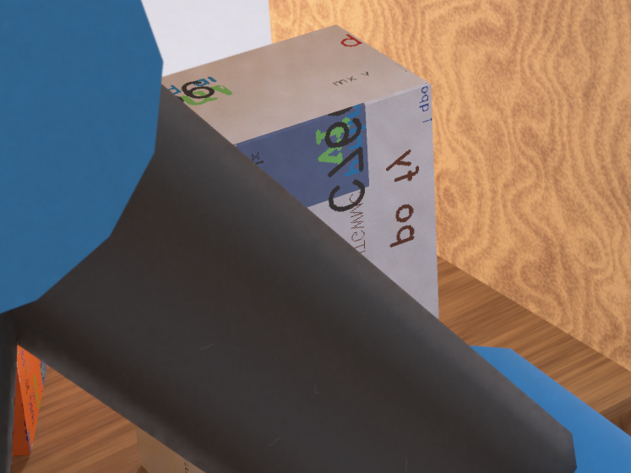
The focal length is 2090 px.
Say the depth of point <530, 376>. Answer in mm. 585
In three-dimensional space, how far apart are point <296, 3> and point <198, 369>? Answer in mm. 483
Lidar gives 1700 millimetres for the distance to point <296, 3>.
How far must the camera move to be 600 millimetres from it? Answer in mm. 1100
